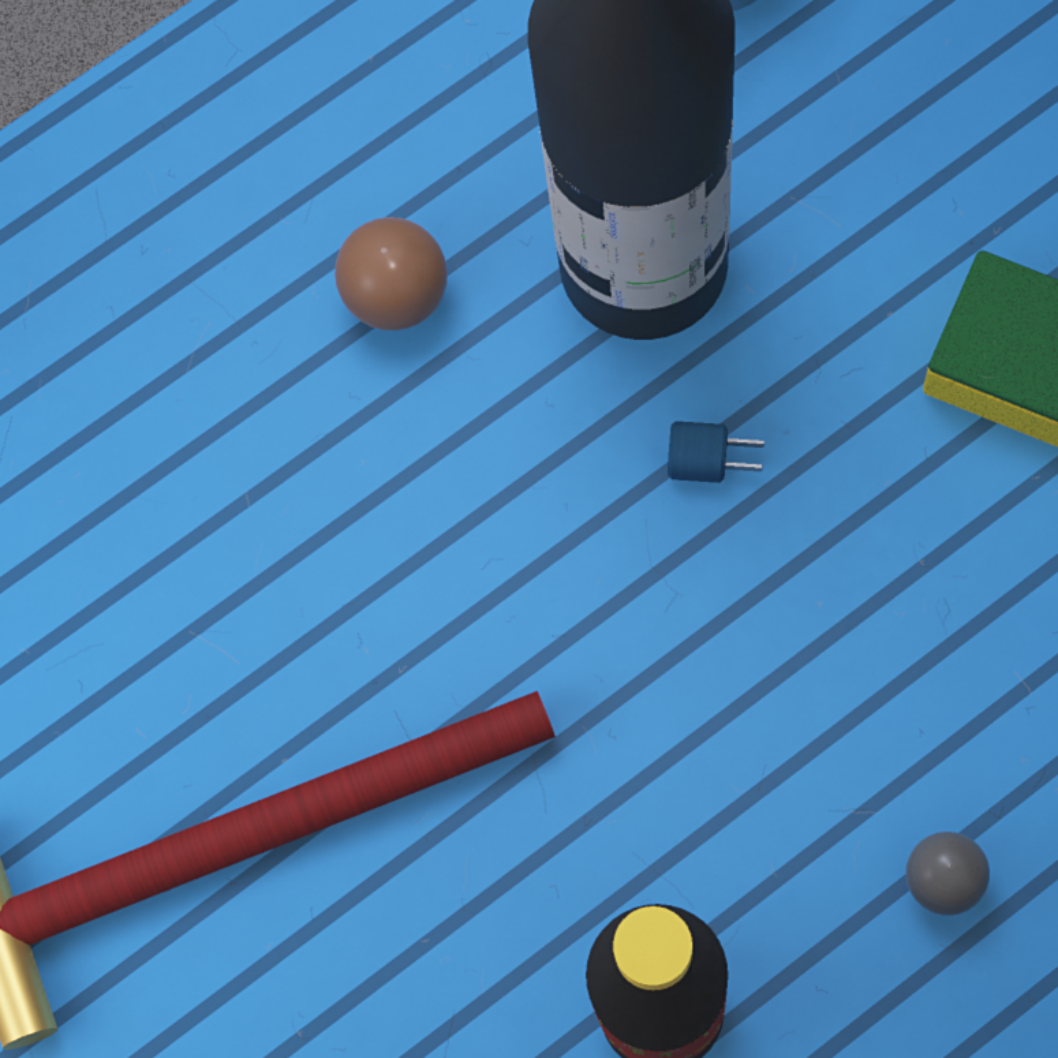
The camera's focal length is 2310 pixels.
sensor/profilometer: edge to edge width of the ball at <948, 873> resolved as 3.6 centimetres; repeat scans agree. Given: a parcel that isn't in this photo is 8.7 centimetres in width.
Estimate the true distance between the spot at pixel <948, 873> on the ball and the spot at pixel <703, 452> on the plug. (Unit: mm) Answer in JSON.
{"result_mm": 225}

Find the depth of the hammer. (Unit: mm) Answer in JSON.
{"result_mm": 1027}

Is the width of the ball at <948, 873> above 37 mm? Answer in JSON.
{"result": false}

